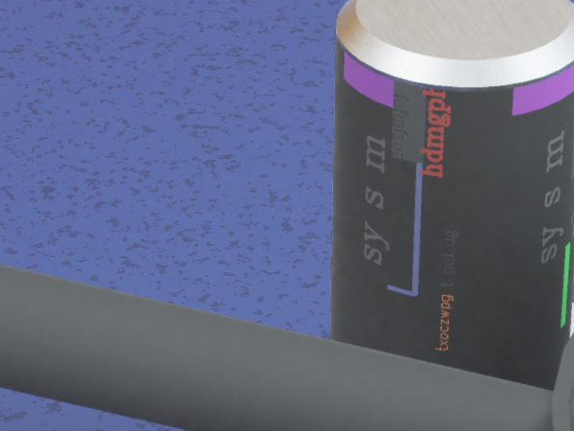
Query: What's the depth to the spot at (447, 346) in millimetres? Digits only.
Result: 682
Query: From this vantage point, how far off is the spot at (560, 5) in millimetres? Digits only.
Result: 673
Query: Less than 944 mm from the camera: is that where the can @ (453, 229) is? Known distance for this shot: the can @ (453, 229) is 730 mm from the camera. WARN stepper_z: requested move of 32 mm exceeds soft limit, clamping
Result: yes
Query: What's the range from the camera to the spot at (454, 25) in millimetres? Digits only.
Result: 727
